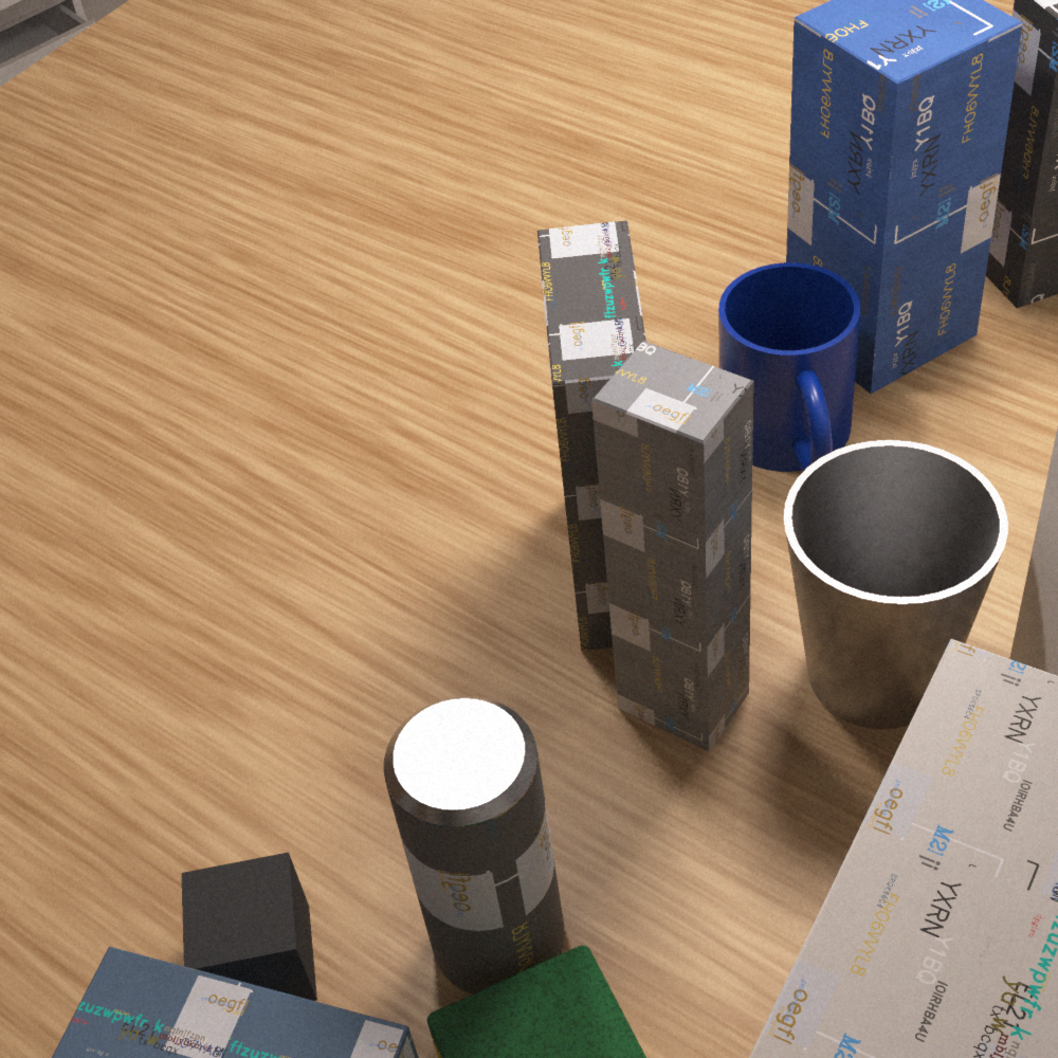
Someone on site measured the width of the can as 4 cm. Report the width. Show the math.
Actual size = 4.0 cm (from the question)
Answer: 4.0 cm
